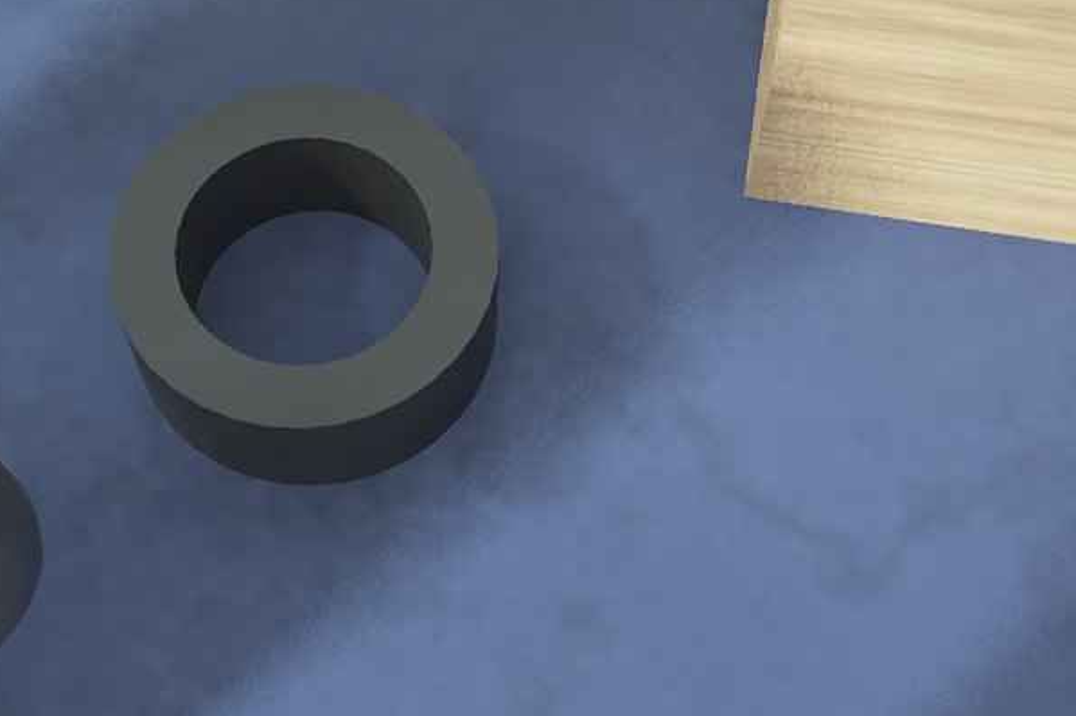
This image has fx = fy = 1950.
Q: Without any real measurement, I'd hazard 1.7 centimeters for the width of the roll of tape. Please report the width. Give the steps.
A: Depth ≈ 24.0 cm
Edge pixels: (129, 343), (494, 222)
Apparent size = sqrt((494 - 129)^2 + (343 - 222)^2) = 385 px
Actual size = depth * apparent size / focal length = 24.0 * 385 / 1950 = 4.7 cm
